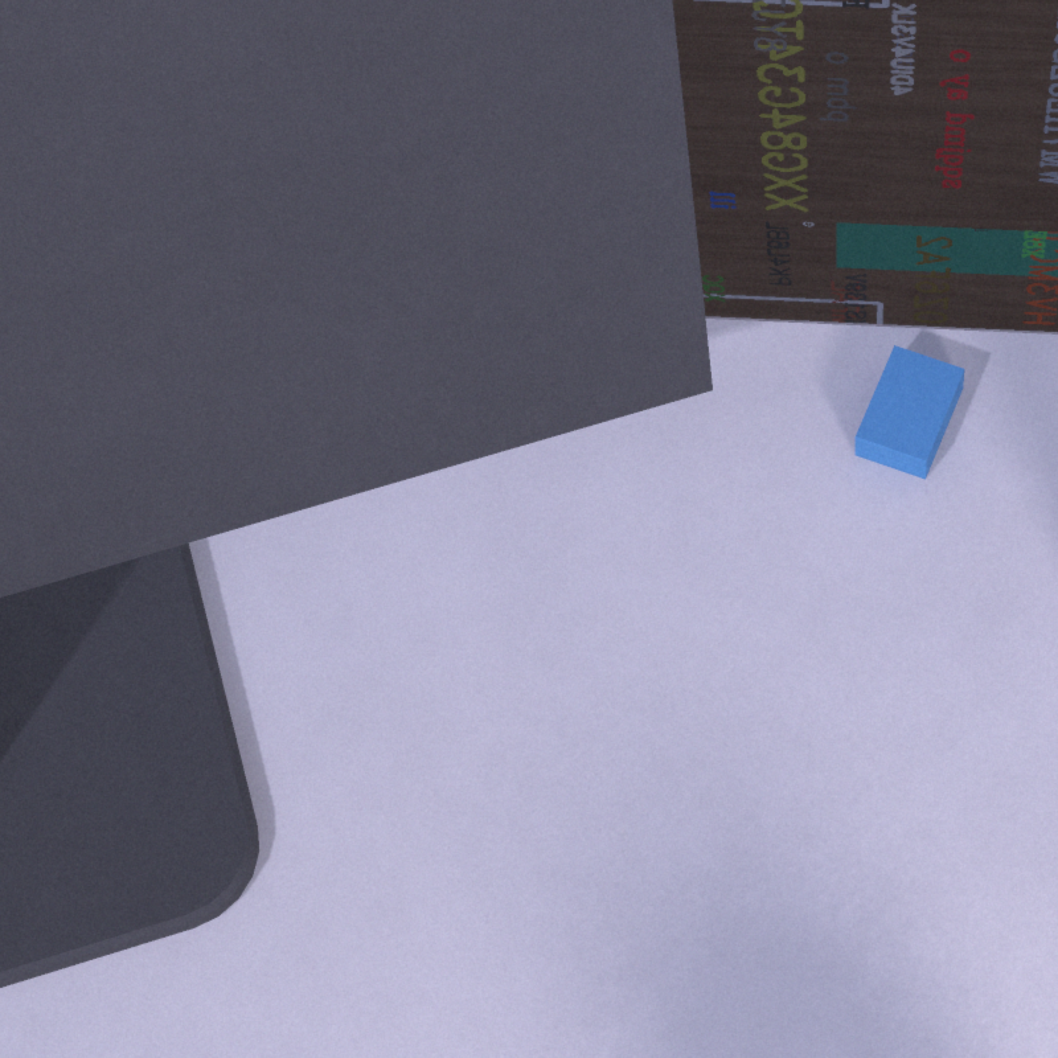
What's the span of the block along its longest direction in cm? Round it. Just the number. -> 4
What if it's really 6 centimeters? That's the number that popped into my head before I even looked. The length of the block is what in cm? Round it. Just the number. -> 4
